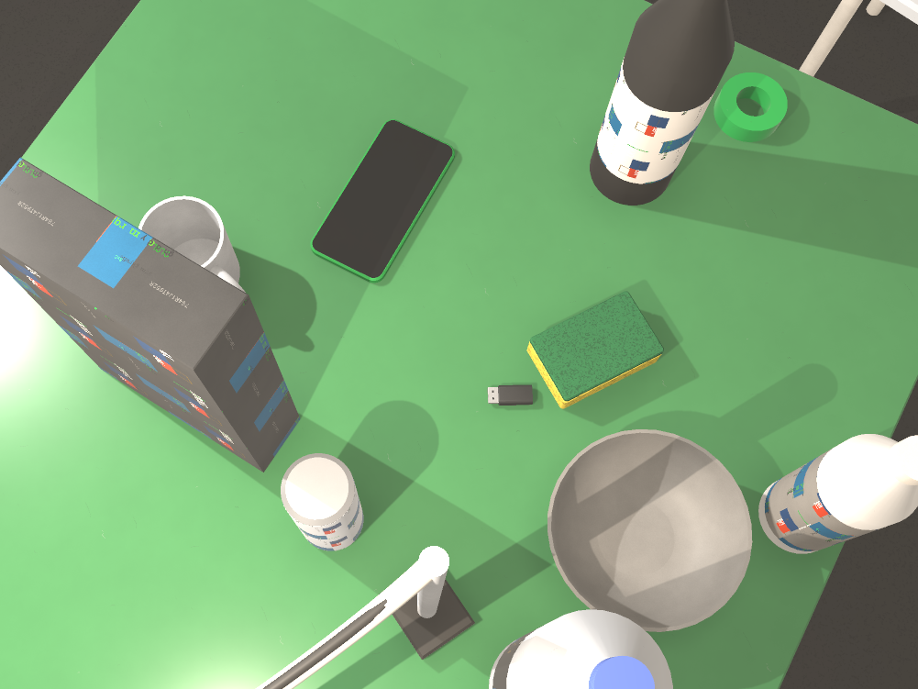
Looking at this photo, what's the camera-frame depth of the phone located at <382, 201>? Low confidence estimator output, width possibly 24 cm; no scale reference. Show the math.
Physical span ≈ 7.5 cm
Opposite edges: (349, 180), (417, 220)
Span in pixels = √((417 − 349)² + (220 − 180)²) = 79 px
Focal length ≈ 970 px
Depth = focal length × physical span / span in pixels = 970 × 7.5 / 79 = 92.1 cm
